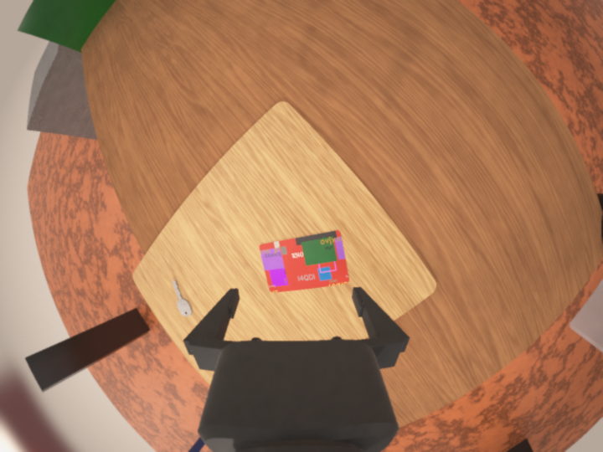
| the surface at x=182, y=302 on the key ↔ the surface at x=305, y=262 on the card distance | 18.2 cm |
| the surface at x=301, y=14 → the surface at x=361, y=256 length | 29.7 cm |
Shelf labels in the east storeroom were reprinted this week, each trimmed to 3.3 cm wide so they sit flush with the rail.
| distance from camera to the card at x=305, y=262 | 23.3 cm |
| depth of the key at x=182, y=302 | 27.8 cm |
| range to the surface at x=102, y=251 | 152.7 cm |
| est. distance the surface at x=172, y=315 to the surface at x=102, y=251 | 197.6 cm |
